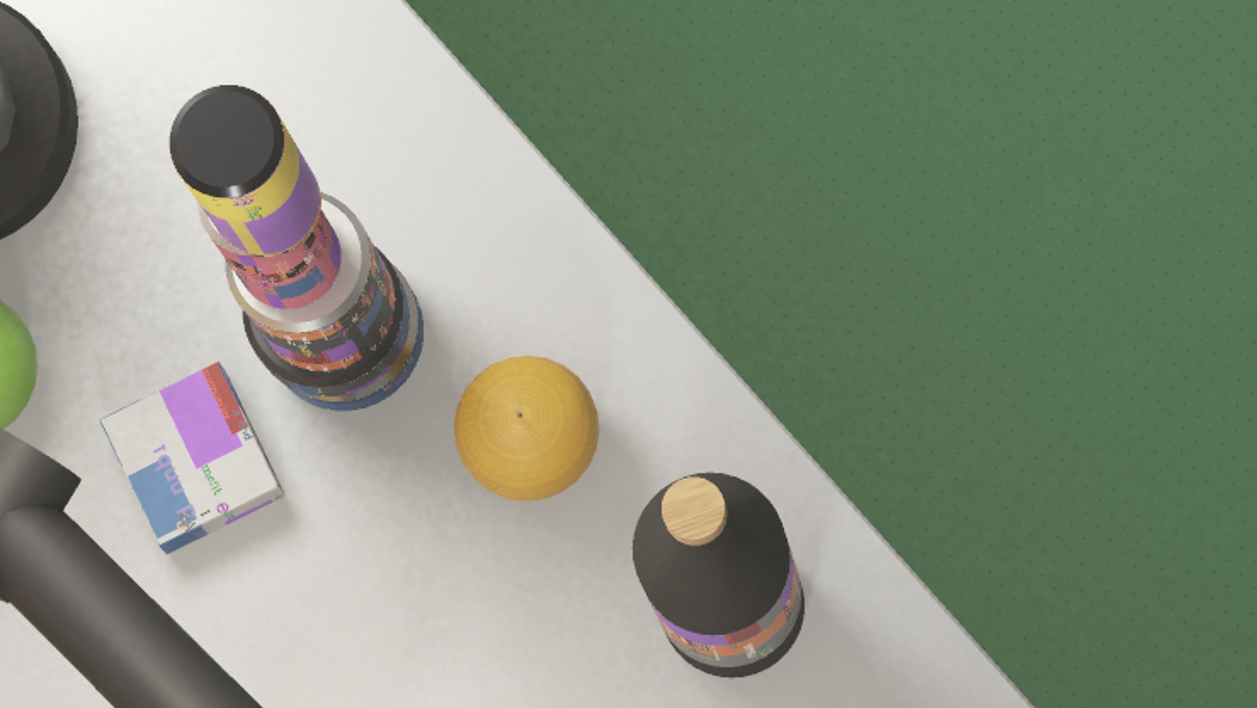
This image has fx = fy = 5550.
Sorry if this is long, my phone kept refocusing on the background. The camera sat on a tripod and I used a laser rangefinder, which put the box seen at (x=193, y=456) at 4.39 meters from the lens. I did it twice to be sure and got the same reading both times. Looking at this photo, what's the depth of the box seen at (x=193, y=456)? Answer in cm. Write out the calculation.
Distance from the camera ≈ 439.0 cm, as given
So the depth is 439.0 cm.
